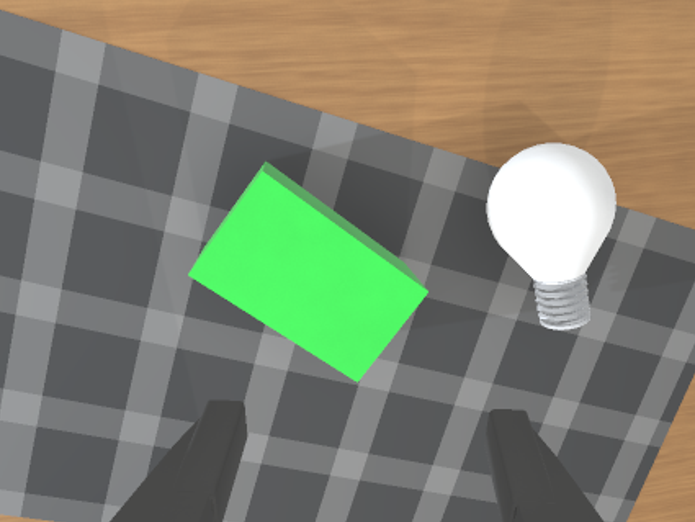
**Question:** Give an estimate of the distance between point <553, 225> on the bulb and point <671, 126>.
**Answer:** I get 114 millimeters.

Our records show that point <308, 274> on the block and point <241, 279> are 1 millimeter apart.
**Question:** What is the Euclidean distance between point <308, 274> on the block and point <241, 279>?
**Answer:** That 1 millimeter doesn't fit this picture. I'd estimate 28 millimeters.

